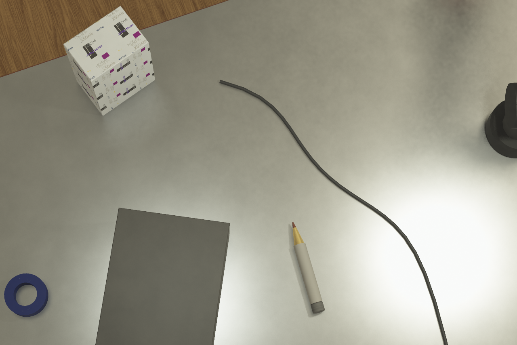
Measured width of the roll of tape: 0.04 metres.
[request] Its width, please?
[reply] 0.04 metres.
